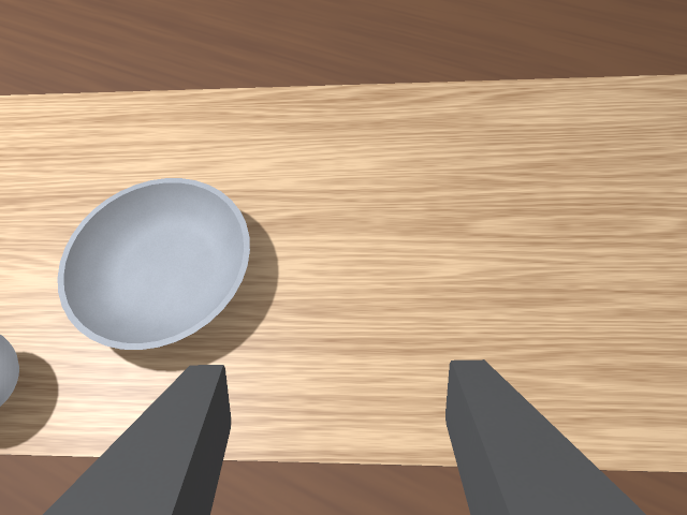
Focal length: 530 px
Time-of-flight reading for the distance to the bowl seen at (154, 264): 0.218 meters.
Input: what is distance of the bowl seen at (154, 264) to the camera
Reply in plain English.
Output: It's 0.218 meters away.
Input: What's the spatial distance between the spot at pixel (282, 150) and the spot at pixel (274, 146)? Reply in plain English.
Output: I get 0.005 meters.
